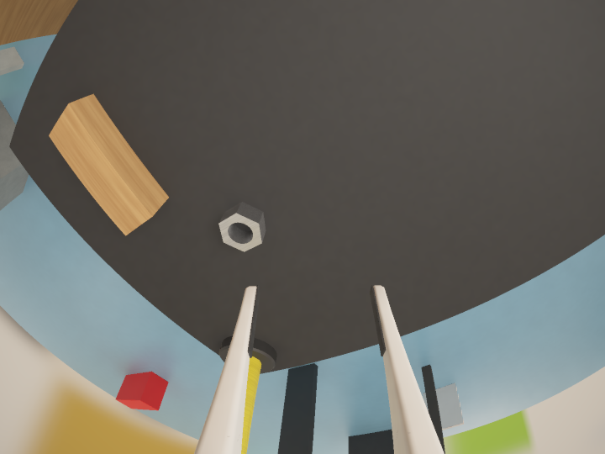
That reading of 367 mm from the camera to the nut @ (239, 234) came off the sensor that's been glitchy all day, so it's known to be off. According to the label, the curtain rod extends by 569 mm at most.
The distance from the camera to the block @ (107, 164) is 212 mm.
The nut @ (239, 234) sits 279 mm from the camera.
